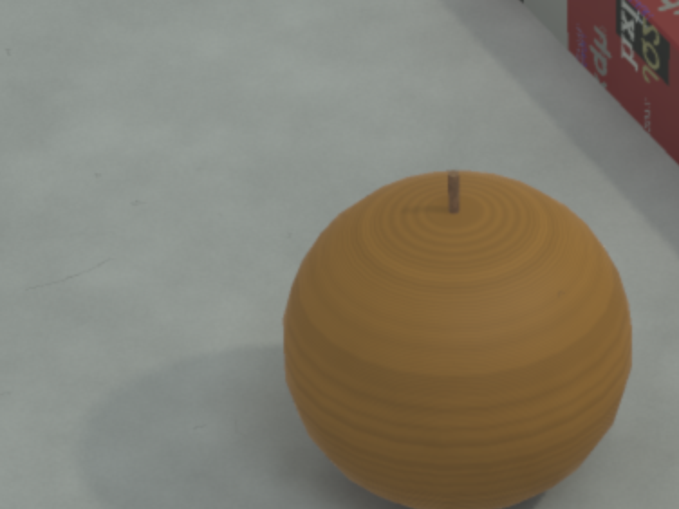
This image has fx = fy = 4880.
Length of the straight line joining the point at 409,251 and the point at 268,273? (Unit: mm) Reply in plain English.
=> Straight line: 120 mm.
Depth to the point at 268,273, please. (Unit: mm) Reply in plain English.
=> Depth: 1191 mm.
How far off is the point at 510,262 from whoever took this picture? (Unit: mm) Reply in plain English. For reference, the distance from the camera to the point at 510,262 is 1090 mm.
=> The camera is 1090 mm from the point at 510,262.
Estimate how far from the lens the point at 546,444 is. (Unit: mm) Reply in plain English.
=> That's 1096 mm.
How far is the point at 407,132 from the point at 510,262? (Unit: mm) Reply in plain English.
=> I get 171 mm.
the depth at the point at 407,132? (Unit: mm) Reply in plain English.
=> The camera is 1257 mm from the point at 407,132.
